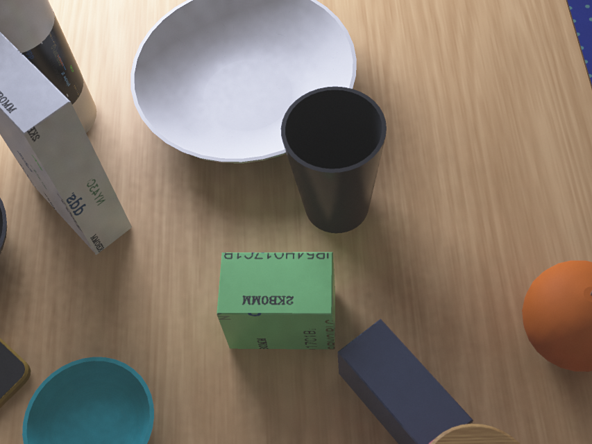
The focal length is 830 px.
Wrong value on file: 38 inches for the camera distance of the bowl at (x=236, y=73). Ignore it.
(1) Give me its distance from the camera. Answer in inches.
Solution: 28.6 inches
